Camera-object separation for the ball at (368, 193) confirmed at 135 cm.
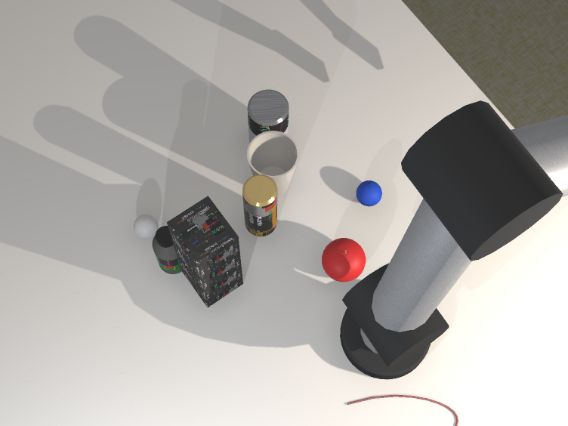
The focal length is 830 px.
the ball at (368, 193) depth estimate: 135 cm.
